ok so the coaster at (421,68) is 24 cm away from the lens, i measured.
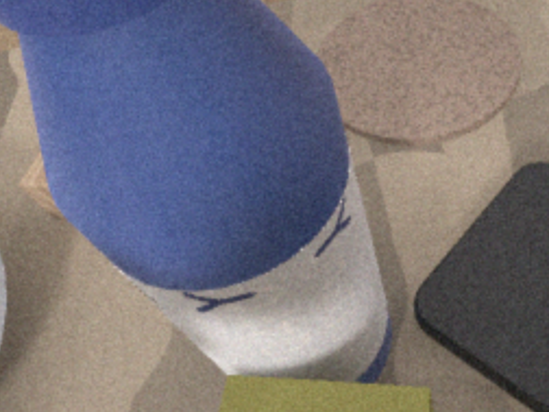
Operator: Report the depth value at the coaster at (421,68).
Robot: 24 cm
